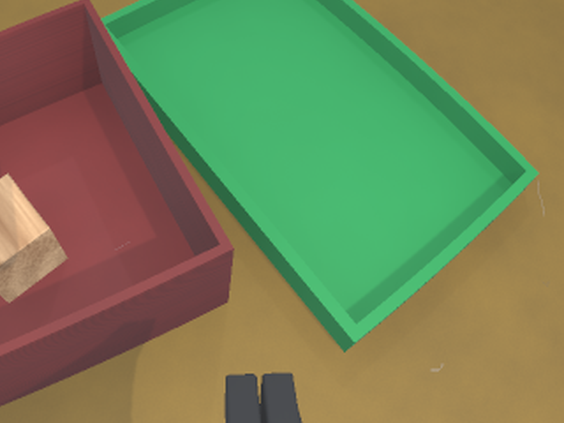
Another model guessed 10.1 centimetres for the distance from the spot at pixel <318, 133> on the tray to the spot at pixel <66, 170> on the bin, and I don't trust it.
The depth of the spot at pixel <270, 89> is 26.4 centimetres.
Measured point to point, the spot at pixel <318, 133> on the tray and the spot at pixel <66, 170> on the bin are 11.5 centimetres apart.
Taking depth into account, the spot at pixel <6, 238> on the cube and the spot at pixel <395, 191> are 16.3 centimetres apart.
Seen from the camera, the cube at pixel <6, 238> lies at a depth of 18.2 centimetres.
